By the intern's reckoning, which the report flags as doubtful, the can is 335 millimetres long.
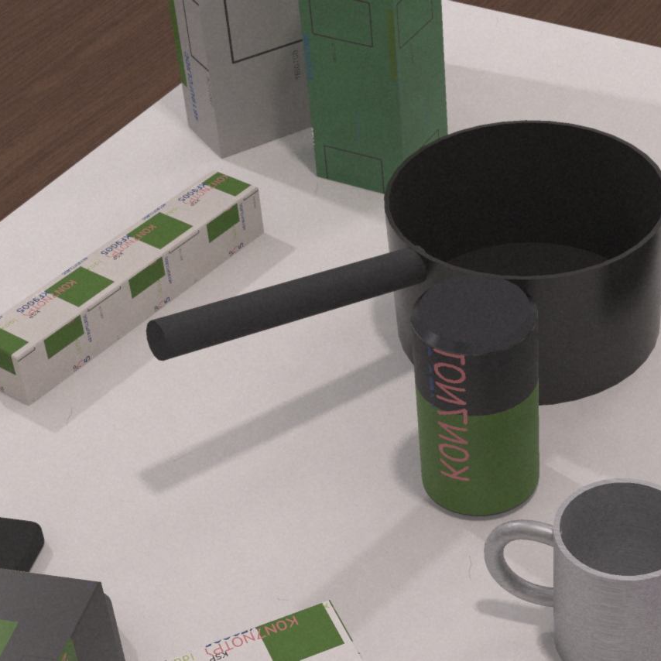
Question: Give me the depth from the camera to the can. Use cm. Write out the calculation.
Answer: Actual size ≈ 13.3 cm
Edges: (473, 275), (477, 515)
Apparent size = √((477 - 473)² + (515 - 275)²) = 240 px
Focal length ≈ 1680 px
Distance from the camera = focal length · actual size / apparent size = 1680 · 13.3 / 240 = 93.1 cm
